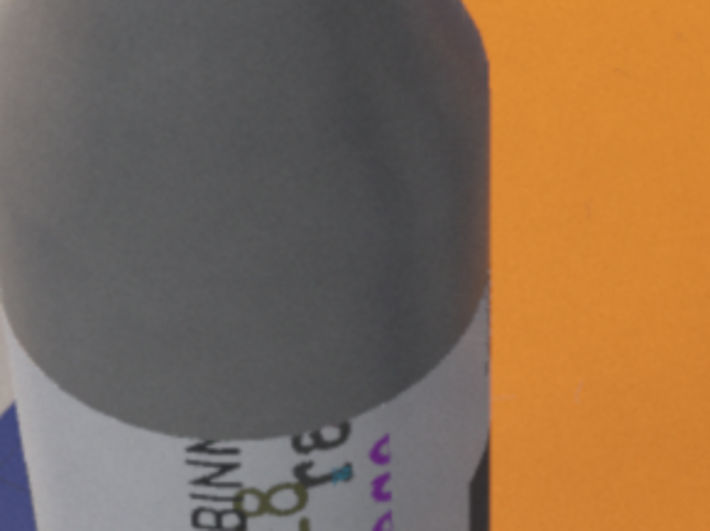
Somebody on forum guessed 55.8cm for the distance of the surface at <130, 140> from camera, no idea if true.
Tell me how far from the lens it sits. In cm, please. Approximately 46.9cm.
